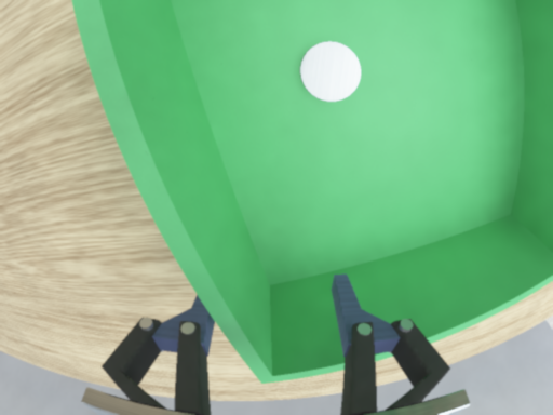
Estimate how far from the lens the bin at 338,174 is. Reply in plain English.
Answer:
Estimated at 12.3 cm.
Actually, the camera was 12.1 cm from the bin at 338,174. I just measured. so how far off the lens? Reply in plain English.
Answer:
The camera is 12.1 cm from the bin at 338,174.
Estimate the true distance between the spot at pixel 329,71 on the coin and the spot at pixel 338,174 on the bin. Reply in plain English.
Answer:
It comes to 4.6 cm.
